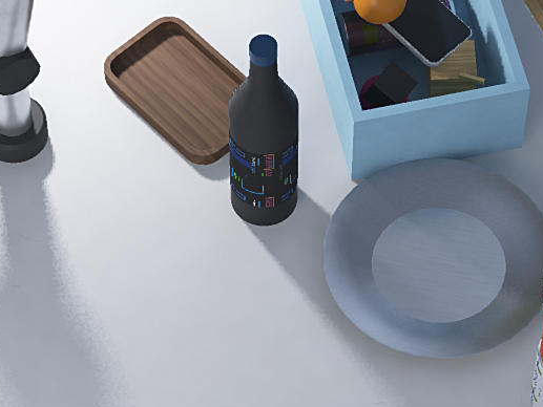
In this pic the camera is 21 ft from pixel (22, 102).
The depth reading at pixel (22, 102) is 21 ft.
